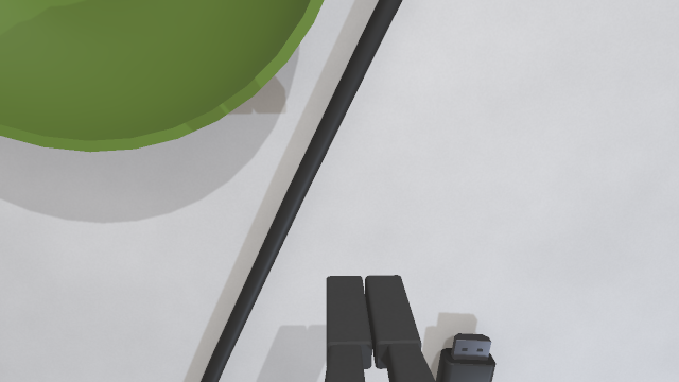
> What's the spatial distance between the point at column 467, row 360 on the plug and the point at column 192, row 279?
Approximately 11.1 cm.
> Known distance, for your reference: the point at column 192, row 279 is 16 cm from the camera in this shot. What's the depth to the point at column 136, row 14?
Approximately 12.9 cm.
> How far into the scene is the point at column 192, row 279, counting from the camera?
16 cm.
